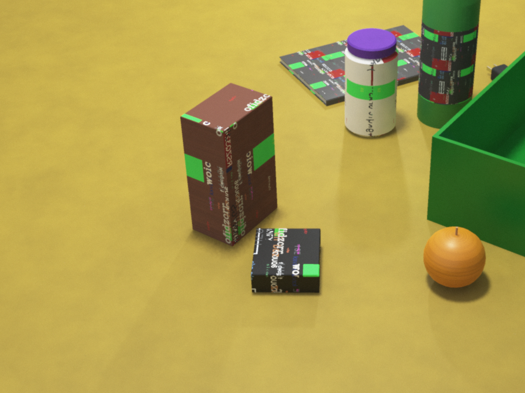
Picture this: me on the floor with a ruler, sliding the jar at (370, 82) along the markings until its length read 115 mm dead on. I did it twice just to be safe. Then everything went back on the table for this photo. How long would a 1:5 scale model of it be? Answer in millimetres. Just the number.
23
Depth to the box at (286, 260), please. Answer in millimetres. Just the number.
822
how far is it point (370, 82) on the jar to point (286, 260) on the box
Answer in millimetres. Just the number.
245
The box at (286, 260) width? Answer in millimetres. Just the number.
59
